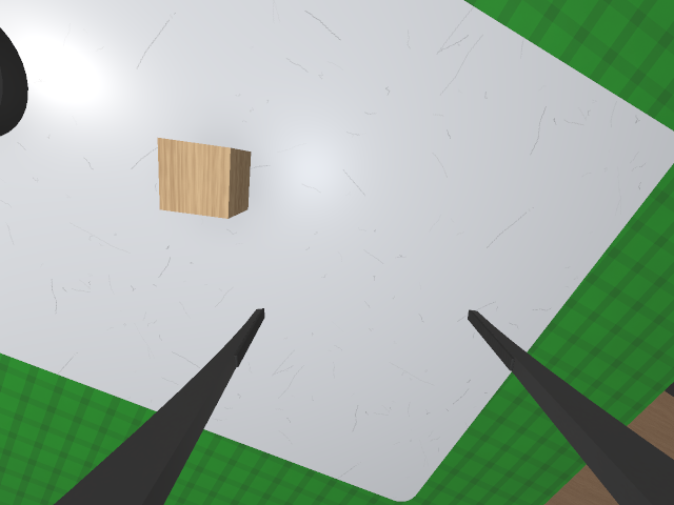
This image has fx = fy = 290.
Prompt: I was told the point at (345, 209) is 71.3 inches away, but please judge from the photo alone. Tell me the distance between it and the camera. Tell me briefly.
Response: Depth: 9.4 inches.

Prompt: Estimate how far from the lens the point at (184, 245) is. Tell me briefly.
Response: That's 9.7 inches.

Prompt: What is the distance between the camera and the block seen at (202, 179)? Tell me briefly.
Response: I'd estimate 7.4 inches.

